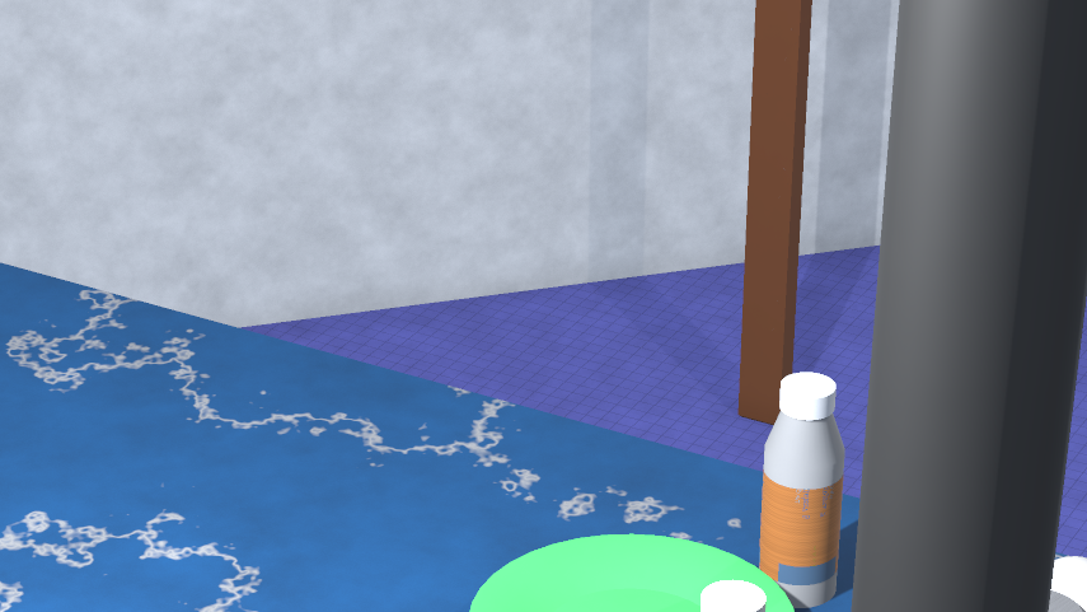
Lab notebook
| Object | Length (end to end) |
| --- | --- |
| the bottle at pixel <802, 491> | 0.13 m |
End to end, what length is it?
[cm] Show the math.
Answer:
True span = 13.0 cm, as given
So the length is 13.0 cm.
